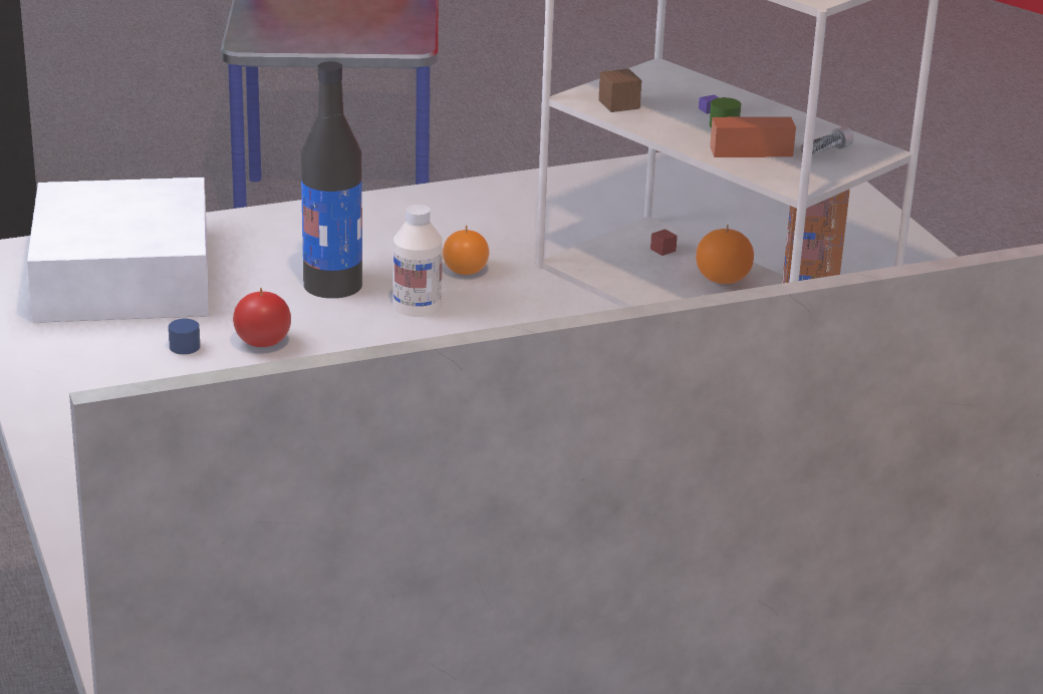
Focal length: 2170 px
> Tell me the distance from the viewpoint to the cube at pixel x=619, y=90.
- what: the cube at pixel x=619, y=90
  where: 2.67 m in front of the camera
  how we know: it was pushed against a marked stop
2.67 m.
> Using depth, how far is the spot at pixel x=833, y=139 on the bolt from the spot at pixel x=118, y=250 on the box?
0.88 m.
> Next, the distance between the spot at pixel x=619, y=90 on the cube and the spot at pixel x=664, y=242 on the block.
0.26 m.
